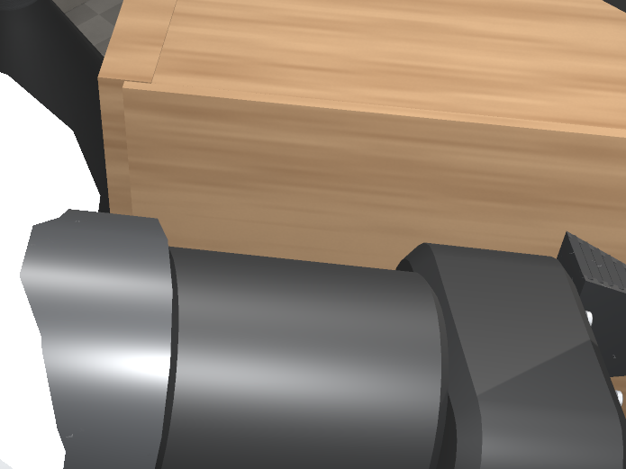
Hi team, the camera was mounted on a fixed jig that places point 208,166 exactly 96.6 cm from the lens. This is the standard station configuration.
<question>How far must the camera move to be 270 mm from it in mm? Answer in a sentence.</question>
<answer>It works out to 696 mm.</answer>
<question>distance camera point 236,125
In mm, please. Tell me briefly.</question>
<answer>Depth: 947 mm.</answer>
